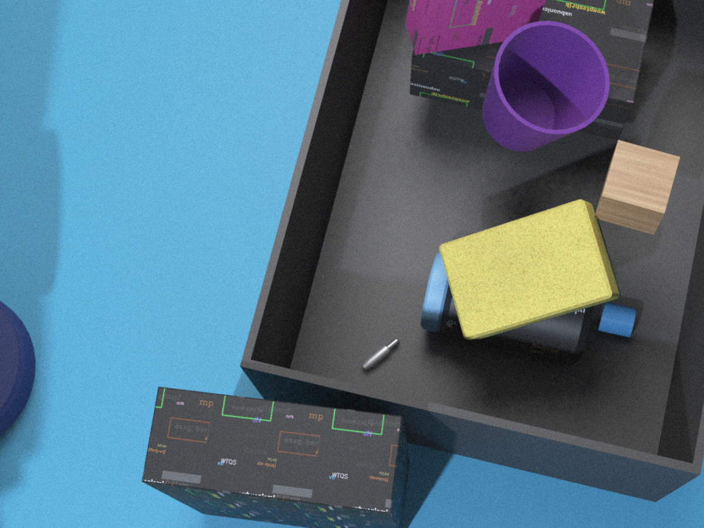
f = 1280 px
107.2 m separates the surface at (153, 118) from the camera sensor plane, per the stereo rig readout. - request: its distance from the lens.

It looks closer to 107.2 cm, so I'd double-check that 107.2 m.

